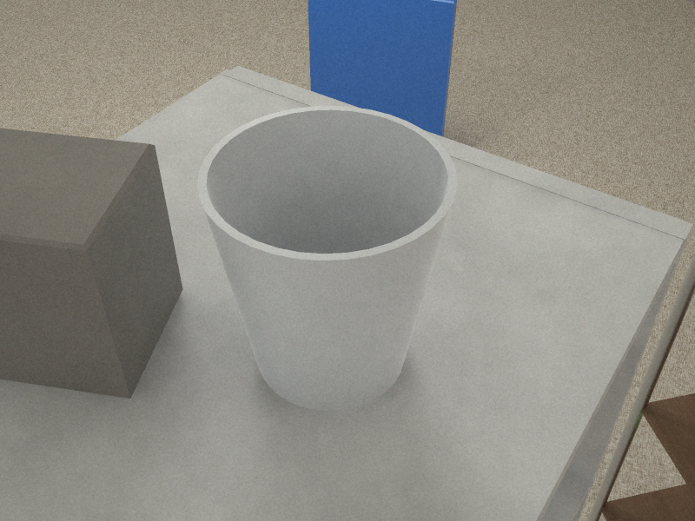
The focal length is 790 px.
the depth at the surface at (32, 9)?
Approximately 345.6 cm

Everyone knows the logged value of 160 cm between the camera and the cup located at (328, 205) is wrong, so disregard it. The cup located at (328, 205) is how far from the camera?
Approximately 31.1 cm

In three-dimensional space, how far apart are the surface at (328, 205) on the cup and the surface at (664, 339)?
Approximately 88.3 cm

